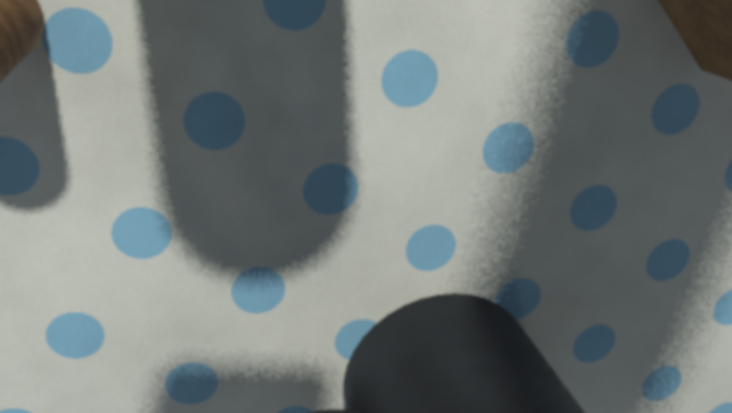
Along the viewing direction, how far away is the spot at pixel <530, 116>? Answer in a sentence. Relative to the camera, the spot at pixel <530, 116> sits at a depth of 8.4 inches.
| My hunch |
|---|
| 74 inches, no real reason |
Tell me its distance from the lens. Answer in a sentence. Measured from the camera, the spot at pixel <530, 116> is 8.4 inches away.
